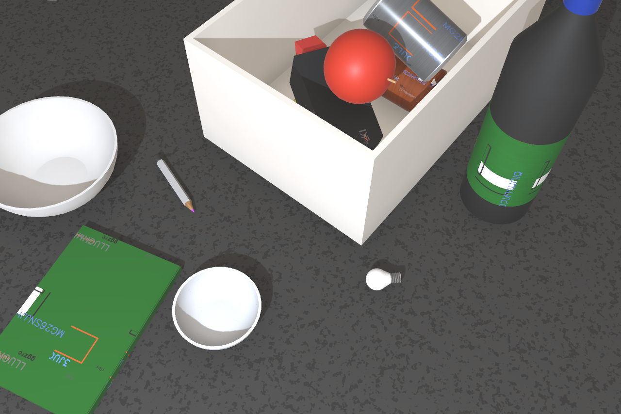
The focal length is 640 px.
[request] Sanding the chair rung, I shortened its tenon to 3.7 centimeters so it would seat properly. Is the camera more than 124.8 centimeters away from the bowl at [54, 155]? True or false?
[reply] False.
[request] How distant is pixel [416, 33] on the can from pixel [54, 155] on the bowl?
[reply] Approximately 47.9 centimeters.
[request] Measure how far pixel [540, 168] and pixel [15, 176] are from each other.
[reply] Approximately 62.3 centimeters.
